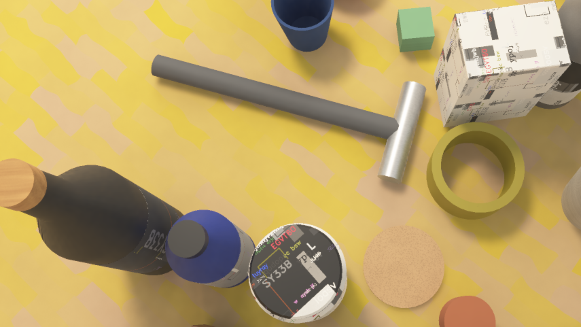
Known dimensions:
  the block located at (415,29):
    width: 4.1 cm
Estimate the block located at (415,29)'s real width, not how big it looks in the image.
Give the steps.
Actual span = 4.1 cm (as stated)
No estimate is needed, so the answer is 4.1 cm.
